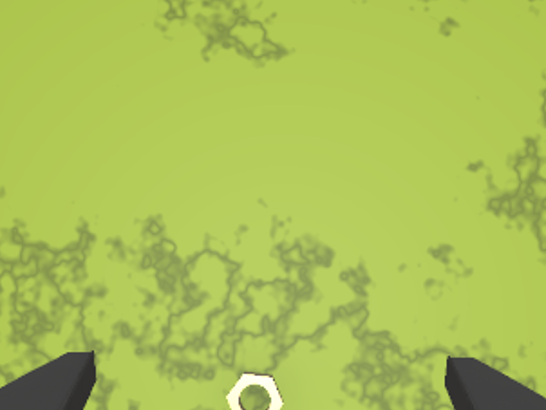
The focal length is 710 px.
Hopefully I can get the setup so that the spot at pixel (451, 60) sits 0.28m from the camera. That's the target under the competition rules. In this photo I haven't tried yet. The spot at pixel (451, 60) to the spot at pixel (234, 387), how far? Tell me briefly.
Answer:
0.109m or so.
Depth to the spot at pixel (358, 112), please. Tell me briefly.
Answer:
0.201m from the camera.
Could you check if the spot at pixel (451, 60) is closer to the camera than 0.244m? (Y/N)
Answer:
Y
